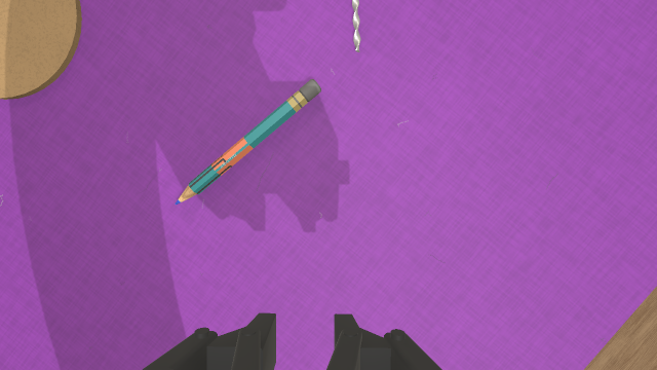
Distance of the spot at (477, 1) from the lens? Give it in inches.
7.6 in

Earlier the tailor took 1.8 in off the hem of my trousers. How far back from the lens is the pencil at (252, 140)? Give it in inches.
7.6 in

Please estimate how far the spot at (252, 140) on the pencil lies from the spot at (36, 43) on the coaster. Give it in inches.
5.8 in

